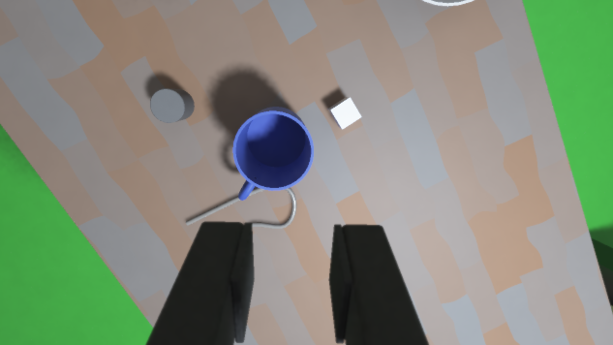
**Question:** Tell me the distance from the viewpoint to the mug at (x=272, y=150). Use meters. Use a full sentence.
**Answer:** The camera is separated from the mug at (x=272, y=150) by 0.452 meters.

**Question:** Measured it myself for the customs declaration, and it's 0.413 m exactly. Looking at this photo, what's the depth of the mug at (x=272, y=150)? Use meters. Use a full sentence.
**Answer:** The camera sees the mug at (x=272, y=150) at a depth of 0.413 meters.

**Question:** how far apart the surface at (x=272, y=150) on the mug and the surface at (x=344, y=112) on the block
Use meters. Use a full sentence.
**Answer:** A string stretched from the surface at (x=272, y=150) on the mug to the surface at (x=344, y=112) on the block would measure 0.102 meters.

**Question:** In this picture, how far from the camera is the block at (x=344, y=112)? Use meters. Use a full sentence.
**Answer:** Seen from the camera, the block at (x=344, y=112) lies at a depth of 0.384 meters.

